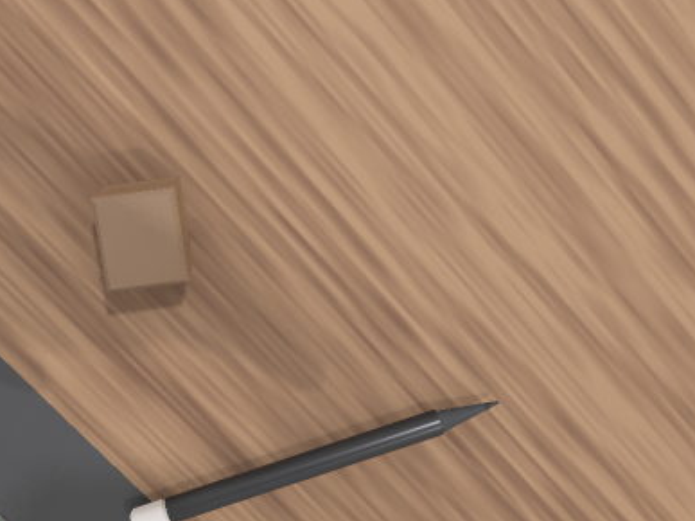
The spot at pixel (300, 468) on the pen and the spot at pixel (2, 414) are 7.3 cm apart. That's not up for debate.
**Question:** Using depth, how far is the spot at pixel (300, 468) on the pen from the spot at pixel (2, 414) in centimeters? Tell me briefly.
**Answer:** The stated value is 7.3 cm.

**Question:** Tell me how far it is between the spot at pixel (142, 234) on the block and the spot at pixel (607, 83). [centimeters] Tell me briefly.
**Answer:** I get 10.8 cm.

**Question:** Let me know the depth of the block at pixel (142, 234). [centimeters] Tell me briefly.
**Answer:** 15.3 cm from the camera.

